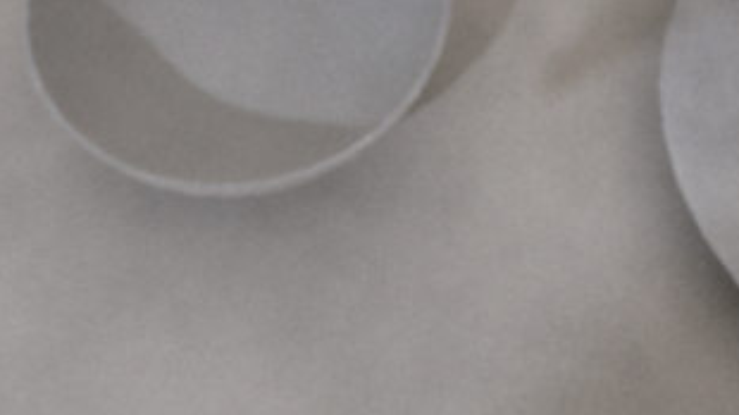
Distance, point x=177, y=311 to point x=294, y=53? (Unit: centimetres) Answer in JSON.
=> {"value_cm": 12.3}
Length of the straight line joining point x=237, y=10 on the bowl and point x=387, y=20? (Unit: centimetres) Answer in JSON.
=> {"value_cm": 6.9}
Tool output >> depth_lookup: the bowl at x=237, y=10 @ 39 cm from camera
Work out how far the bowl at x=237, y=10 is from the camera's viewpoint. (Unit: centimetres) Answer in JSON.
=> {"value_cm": 39}
